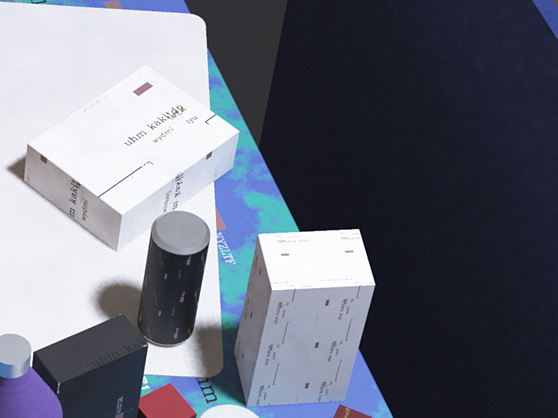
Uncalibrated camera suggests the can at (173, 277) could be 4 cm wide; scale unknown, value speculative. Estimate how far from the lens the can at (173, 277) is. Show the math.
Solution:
Physical size ~ 5.2 cm
Edge pixels: (144, 273), (201, 282)
Apparent size = sqrt((201 - 144)**2 + (282 - 273)**2) = 58 px
Focal length ~ 2290 px
Depth = focal length * physical size / apparent size = 2290 * 5.2 / 58 = 205.3 cm
